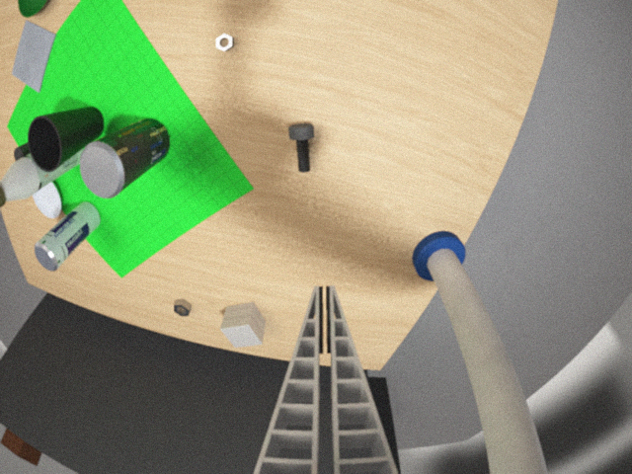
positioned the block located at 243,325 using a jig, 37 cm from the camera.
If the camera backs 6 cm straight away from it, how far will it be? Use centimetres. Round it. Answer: 43 cm.
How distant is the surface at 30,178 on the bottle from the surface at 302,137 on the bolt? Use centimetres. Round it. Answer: 29 cm.
